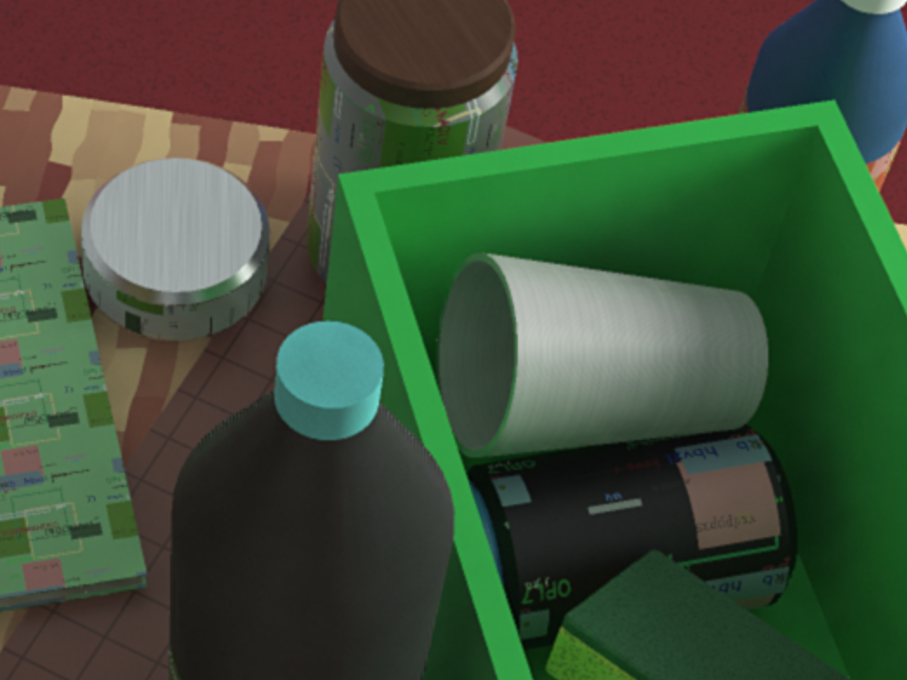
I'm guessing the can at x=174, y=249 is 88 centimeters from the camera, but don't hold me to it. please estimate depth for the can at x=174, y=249 Around 100.4 centimeters.
